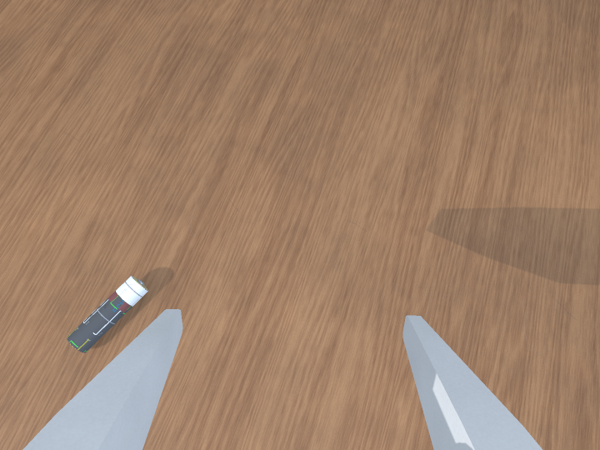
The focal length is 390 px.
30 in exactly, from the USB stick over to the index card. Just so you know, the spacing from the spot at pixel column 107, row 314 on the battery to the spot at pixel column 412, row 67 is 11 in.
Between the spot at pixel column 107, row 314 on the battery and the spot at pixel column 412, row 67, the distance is 11 in.
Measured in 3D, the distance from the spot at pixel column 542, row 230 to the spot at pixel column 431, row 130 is 4 in.
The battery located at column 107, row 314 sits 9 in from the camera.
